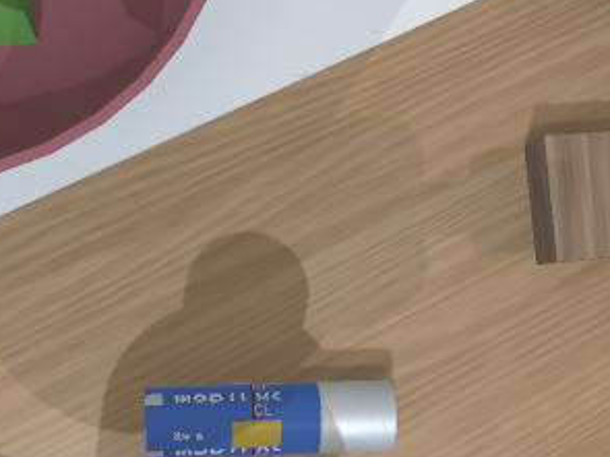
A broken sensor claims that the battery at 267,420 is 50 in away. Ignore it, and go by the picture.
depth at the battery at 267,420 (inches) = 11
